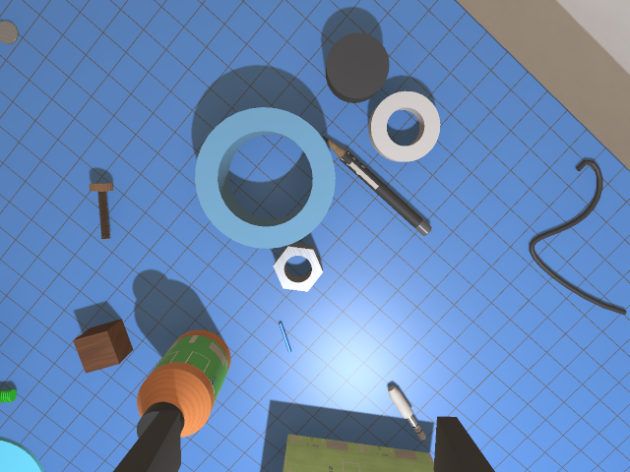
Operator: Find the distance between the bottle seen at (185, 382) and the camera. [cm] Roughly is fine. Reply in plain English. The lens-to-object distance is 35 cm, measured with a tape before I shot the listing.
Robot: The answer is 35 cm.
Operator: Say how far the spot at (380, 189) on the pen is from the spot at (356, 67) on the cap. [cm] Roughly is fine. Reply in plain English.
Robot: Straight line: 10 cm.
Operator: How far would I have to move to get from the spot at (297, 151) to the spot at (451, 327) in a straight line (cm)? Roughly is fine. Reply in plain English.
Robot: It comes to 22 cm.
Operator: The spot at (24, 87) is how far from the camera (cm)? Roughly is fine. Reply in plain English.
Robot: It's 40 cm away.
